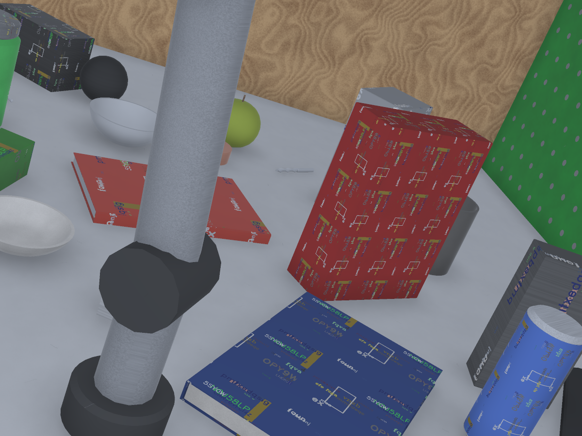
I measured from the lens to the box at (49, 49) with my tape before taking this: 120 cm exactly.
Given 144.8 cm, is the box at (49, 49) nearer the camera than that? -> Yes
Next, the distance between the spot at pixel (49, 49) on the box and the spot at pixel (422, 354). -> 72.4 cm
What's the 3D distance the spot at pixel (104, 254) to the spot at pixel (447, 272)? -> 52.1 cm
